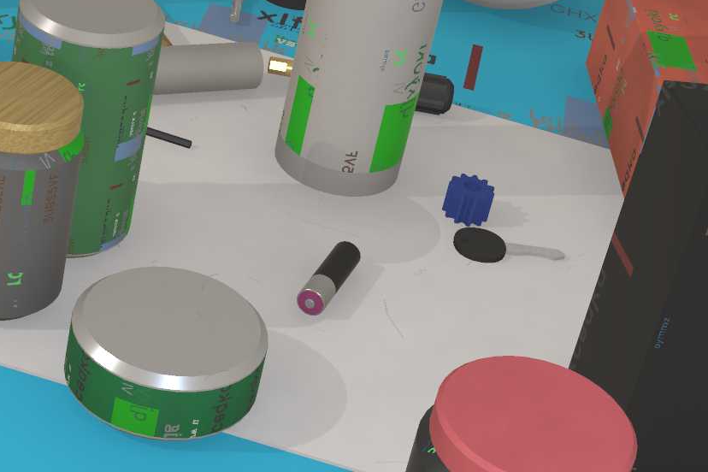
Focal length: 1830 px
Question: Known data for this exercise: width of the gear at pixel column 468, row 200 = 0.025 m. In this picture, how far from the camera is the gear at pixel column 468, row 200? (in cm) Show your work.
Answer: True span = 2.5 cm (as stated)
Opposite edges: (446, 193), (490, 206)
Apparent span = sqrt((490 - 446)^2 + (206 - 193)^2) = 46 px
Depth = focal length * true span / apparent span = 1830 * 2.5 / 46 = 99.5 cm
